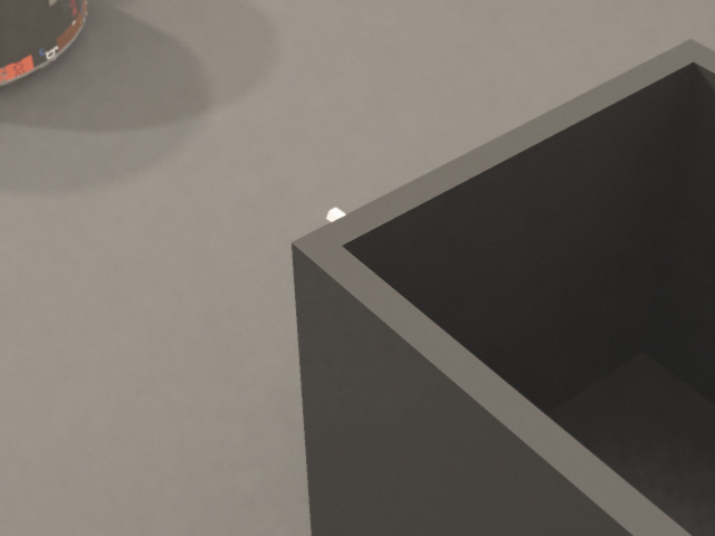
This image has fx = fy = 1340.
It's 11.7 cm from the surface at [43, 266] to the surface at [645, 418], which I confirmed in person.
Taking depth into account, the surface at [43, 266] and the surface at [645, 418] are 11.7 cm apart.
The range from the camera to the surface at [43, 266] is 25.8 cm.
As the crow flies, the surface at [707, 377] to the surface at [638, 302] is 1.7 cm.
